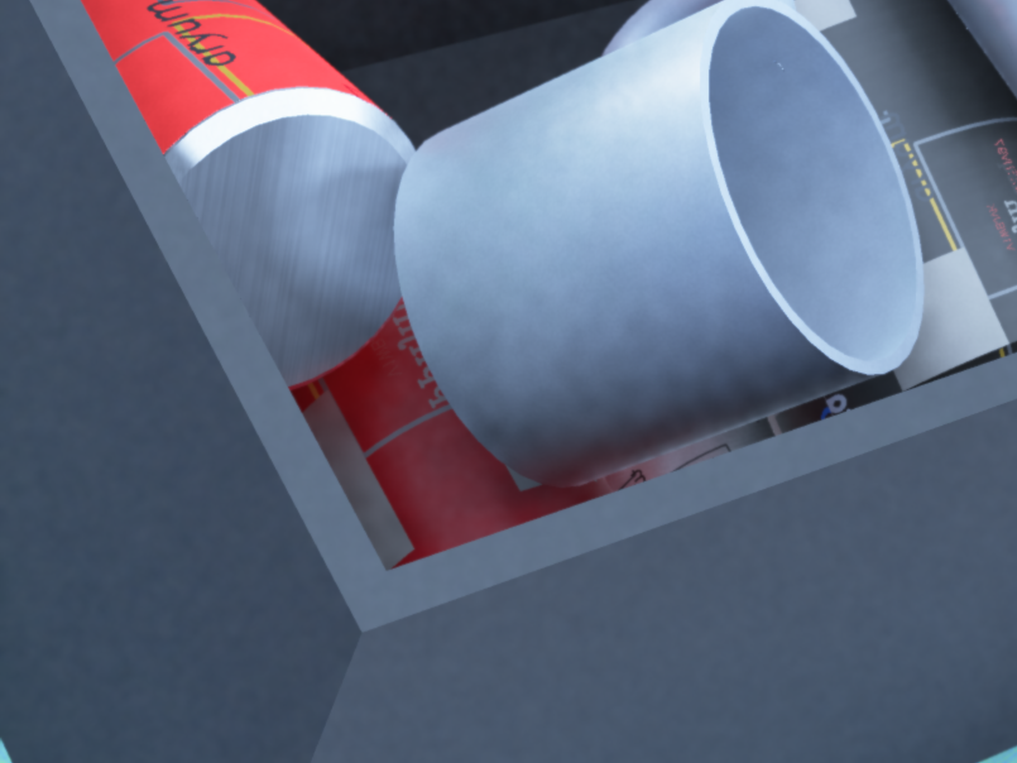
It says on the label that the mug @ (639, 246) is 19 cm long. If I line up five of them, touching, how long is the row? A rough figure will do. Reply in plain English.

It works out to 95 cm.

